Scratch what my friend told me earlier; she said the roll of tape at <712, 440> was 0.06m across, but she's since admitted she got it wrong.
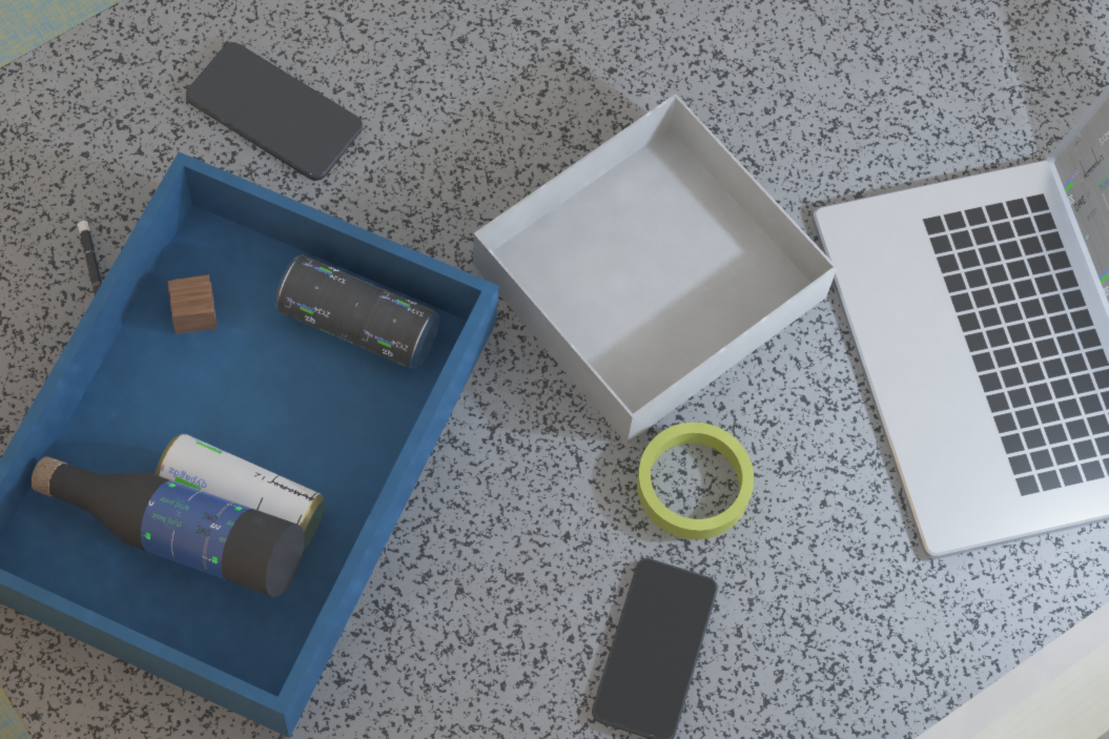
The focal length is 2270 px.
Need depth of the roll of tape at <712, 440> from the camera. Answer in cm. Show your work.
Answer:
Physical span ≈ 9.5 cm
Opposite edges: (637, 480), (753, 480)
Apparent span = 753 − 637 = 116 px
Depth = focal length × physical span / apparent span = 2270 × 9.5 / 116 = 185.9 cm
